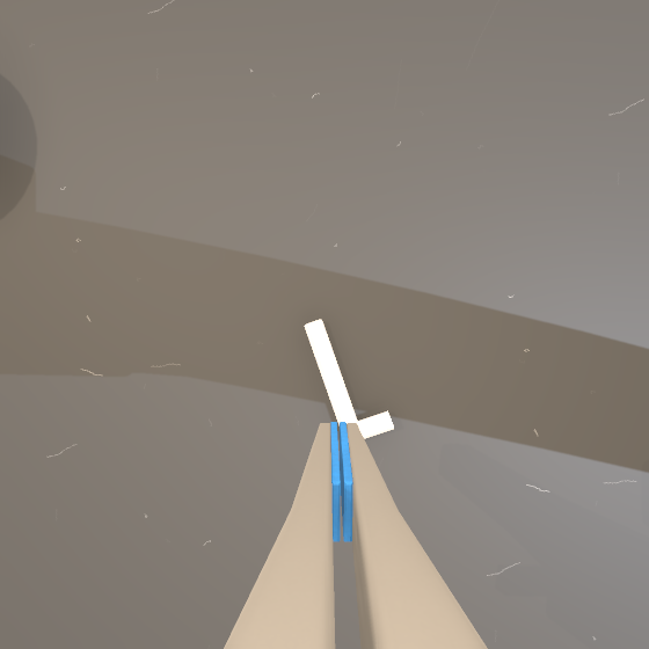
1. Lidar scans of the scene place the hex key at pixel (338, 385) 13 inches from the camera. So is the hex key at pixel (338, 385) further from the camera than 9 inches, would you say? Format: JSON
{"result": true}
